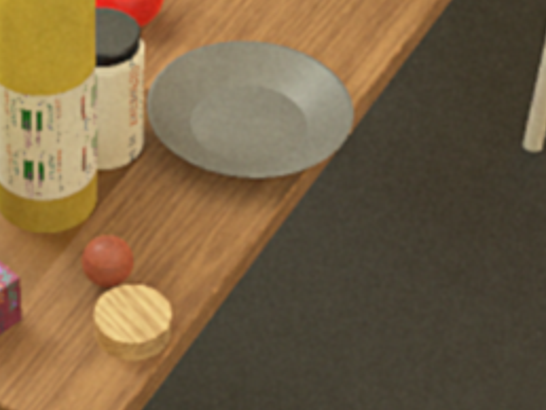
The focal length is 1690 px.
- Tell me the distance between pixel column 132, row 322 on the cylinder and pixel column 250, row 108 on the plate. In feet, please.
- about 1 ft
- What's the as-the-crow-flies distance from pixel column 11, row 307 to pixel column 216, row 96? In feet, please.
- about 1.1 ft
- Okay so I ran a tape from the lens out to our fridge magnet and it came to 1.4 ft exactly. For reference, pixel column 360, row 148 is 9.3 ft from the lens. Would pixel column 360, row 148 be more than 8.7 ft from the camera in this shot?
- yes
